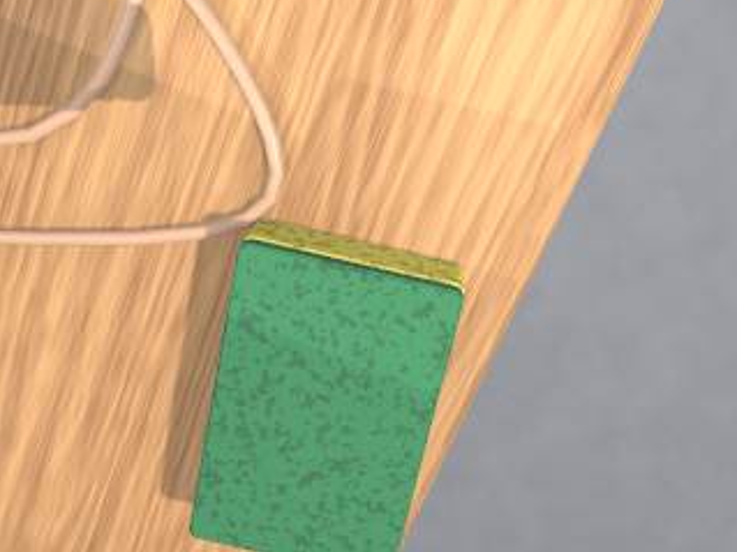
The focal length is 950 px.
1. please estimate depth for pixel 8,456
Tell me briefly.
Close to 14.6 inches.
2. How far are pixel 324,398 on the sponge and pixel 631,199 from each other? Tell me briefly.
~30.7 inches
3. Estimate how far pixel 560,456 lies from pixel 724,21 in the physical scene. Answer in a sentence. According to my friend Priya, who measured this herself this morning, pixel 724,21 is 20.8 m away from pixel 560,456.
That 20.8 m doesn't fit this picture. I'd estimate 20.8 inches.
